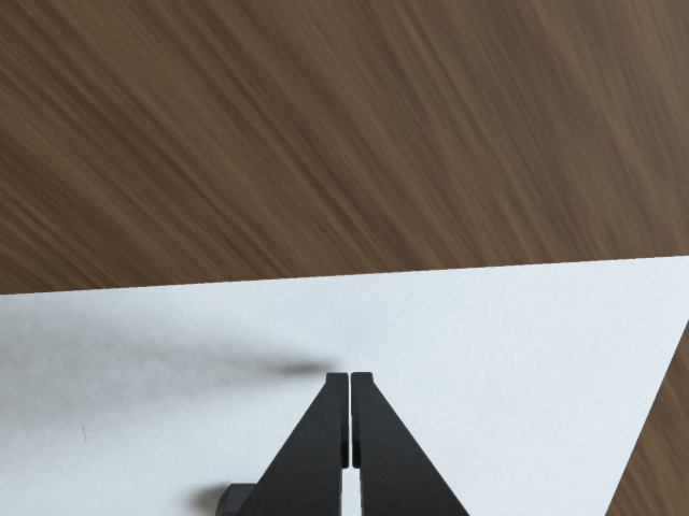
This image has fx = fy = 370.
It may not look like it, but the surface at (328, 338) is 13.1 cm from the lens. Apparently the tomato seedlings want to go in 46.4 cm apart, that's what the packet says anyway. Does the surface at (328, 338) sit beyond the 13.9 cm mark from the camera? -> no
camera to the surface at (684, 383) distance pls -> 14.4 cm
